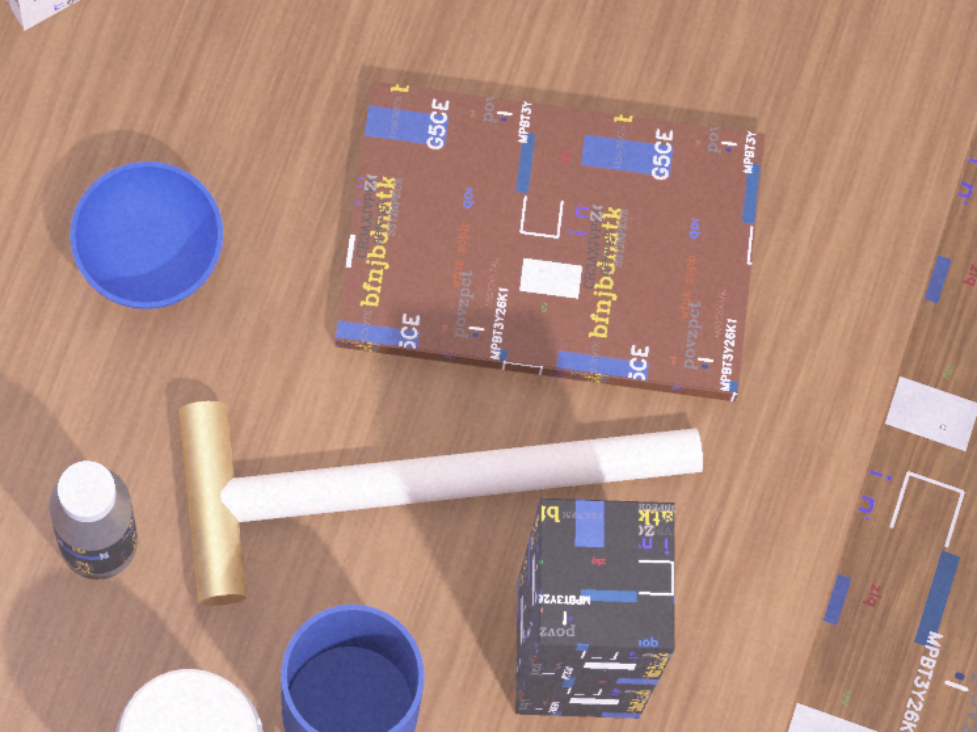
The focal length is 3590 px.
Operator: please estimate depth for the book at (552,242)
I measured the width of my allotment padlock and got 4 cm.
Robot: 205 cm.
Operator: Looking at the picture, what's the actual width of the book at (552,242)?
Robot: 16 cm.
